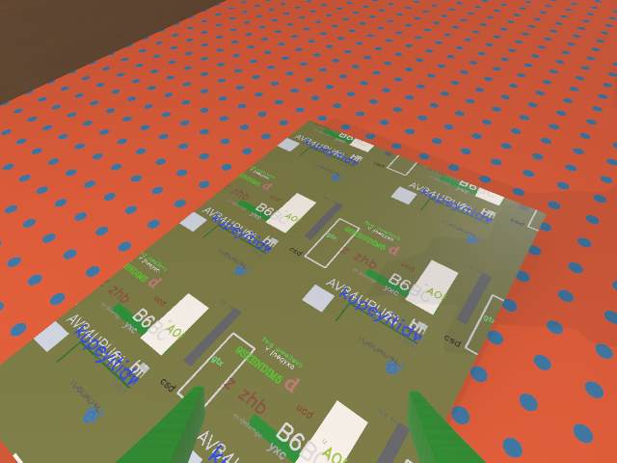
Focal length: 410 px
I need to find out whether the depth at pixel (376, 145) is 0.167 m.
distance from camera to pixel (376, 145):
0.29 m.
